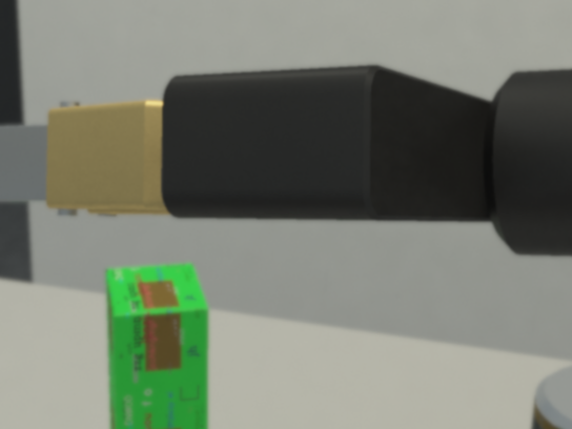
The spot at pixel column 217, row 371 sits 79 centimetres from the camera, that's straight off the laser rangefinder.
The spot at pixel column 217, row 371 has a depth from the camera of 79 centimetres.
